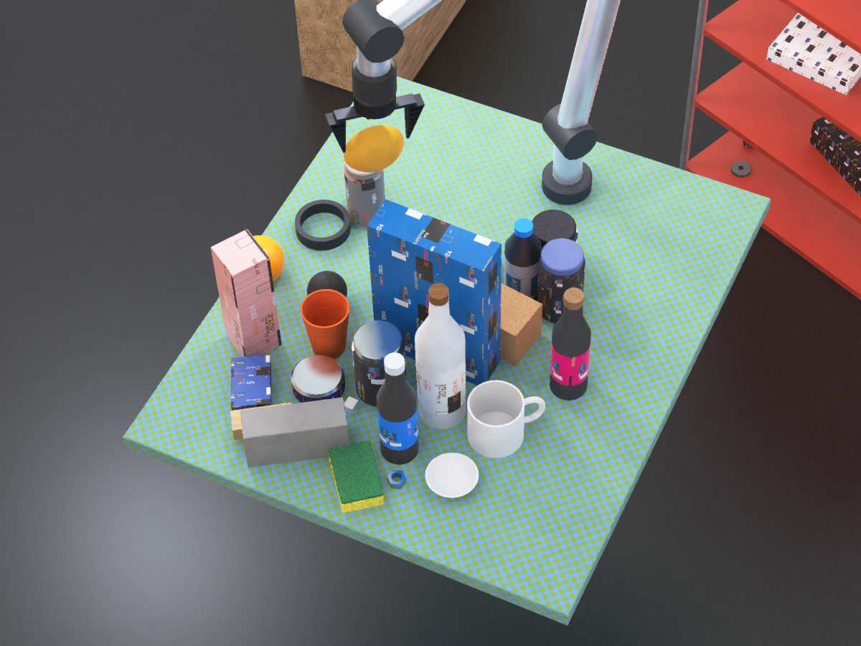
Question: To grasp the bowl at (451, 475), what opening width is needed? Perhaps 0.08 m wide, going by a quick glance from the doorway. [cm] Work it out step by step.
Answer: Depth: about 292.4 cm
Endpoints: (425, 475), (478, 475)
Span in the image = 478 - 425 = 53 px
Focal length: about 1900 px
Actual span = depth * span in the image / focal length = 292.4 * 53 / 1900 = 8.2 cm
